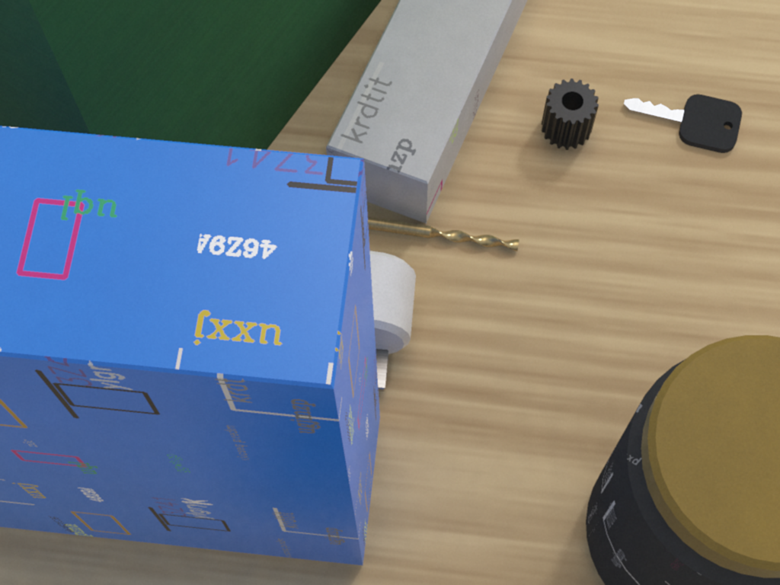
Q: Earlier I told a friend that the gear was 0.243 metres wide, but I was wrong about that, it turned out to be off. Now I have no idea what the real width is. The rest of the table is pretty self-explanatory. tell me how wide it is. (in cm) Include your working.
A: Depth ≈ 52.9 cm
Opposite edges: (544, 109), (594, 119)
Size in the image = √((594 − 544)² + (119 − 109)²) = 51 px
Focal length ≈ 1250 px
Physical size = depth × size in the image / focal length = 52.9 × 51 / 1250 = 2.2 cm
